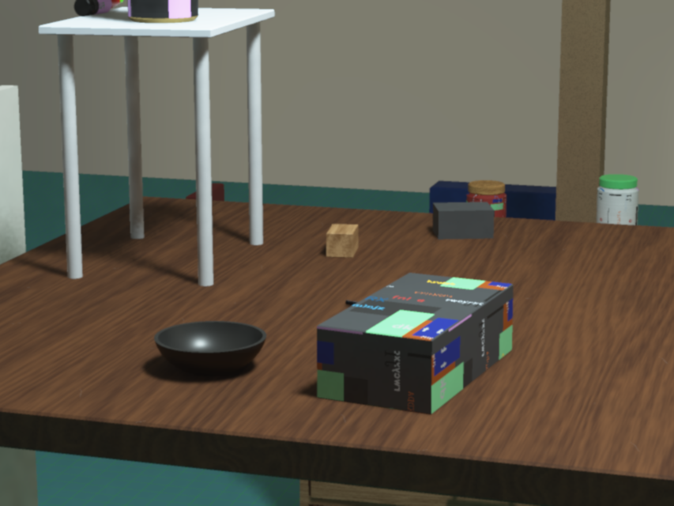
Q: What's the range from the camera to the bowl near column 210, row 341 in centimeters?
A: roughly 127 cm
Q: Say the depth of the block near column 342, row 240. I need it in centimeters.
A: roughly 159.6 cm
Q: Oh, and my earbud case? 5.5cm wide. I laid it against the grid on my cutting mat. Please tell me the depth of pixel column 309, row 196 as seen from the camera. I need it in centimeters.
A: roughly 607.9 cm
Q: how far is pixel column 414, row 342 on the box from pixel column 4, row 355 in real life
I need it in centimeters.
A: roughly 35.5 cm
